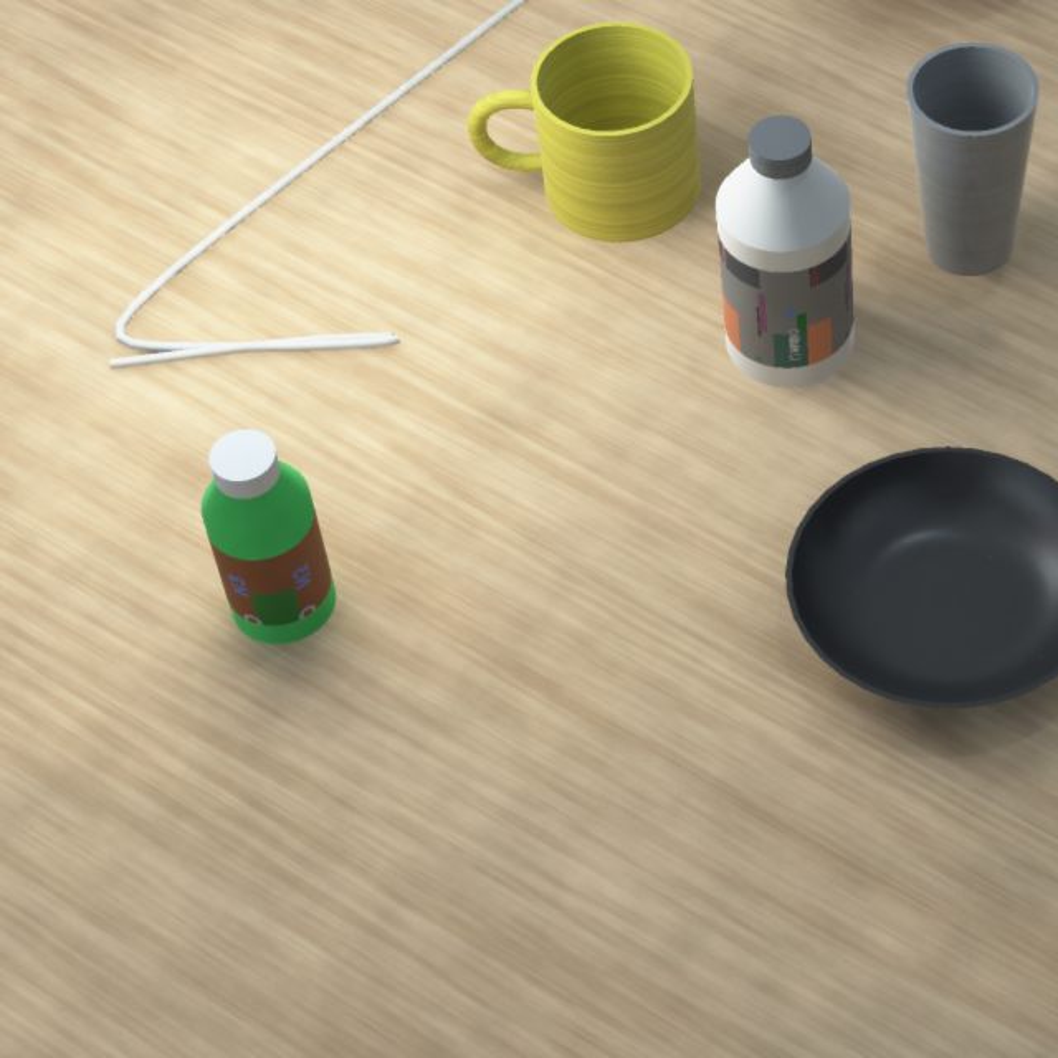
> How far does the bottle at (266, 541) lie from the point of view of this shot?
1.36 m
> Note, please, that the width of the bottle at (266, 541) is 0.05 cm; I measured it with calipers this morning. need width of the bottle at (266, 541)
Roughly 0.05 m. The 0.05 cm figure must have the wrong number or unit.
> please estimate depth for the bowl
1.43 m
